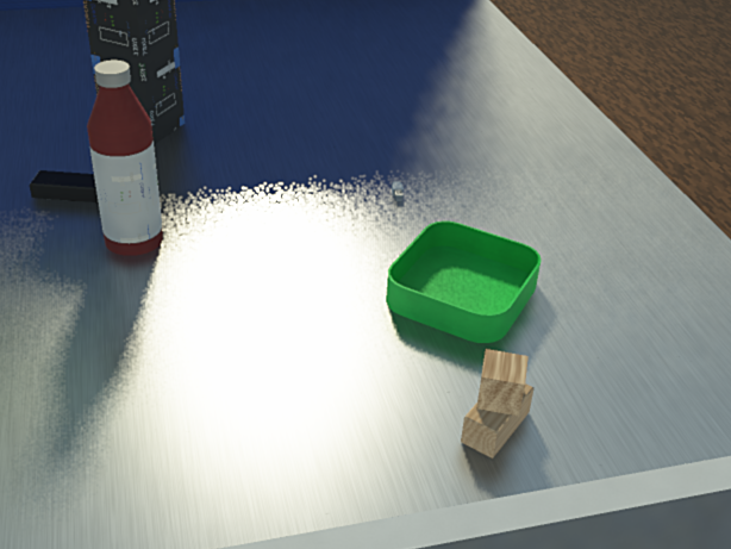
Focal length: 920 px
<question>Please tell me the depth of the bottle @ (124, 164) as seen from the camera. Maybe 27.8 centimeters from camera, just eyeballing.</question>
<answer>84.9 centimeters</answer>
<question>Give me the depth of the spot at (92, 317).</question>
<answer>83 centimeters</answer>
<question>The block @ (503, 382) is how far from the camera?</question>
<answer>69.3 centimeters</answer>
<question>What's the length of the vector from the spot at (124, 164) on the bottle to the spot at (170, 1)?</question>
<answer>28.3 centimeters</answer>
